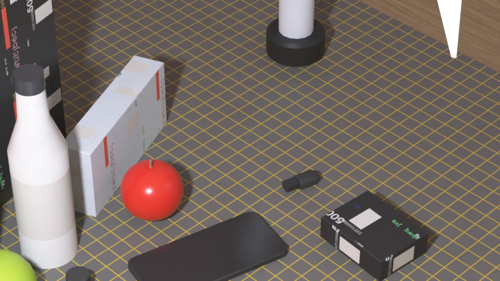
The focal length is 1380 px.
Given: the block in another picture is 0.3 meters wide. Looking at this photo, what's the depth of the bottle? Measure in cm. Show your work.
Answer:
Physical span ~ 5.9 cm
Edges: (9, 170), (69, 162)
Span in pixels = sqrt((69 - 9)**2 + (170 - 162)**2) = 61 px
Depth = focal length * physical span / span in pixels = 1380 * 5.9 / 61 = 133.5 cm
